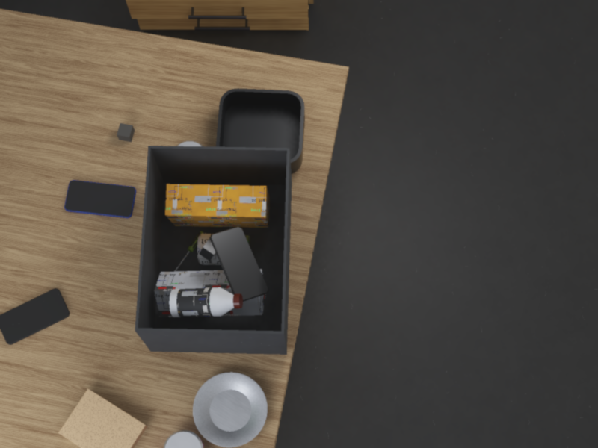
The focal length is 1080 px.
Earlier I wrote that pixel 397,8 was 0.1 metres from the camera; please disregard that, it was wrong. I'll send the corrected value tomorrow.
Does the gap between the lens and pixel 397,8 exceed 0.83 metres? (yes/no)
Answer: yes
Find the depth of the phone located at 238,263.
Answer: Approximately 2.26 metres.
